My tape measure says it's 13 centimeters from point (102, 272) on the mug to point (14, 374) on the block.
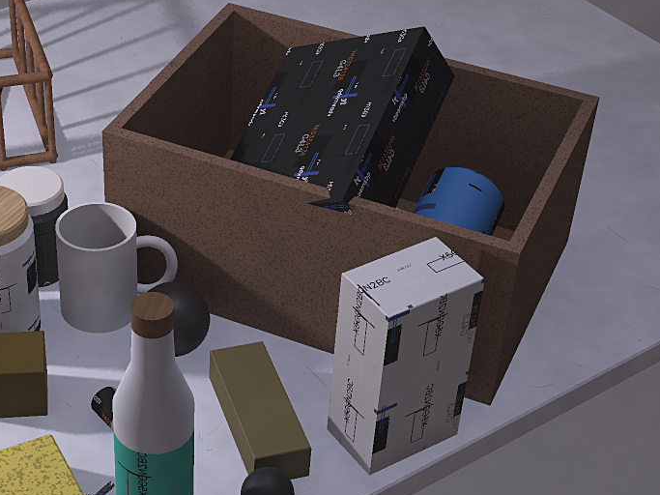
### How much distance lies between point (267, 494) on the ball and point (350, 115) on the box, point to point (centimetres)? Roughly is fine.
35 centimeters

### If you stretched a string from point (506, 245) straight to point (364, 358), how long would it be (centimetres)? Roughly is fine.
15 centimeters

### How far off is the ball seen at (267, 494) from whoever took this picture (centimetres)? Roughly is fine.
111 centimeters

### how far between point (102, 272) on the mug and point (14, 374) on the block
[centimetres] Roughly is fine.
13 centimeters

